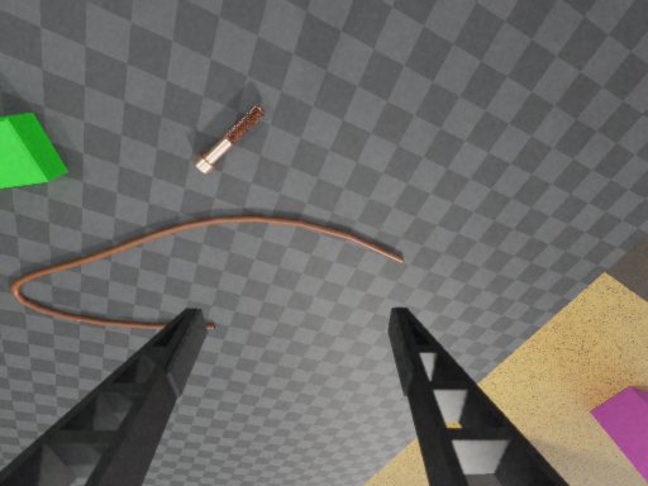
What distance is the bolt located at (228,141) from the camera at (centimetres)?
18.8 centimetres.
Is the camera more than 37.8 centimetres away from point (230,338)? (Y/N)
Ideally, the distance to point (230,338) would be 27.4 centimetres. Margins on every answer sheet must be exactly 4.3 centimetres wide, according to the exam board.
N.
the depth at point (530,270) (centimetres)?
27.8 centimetres.
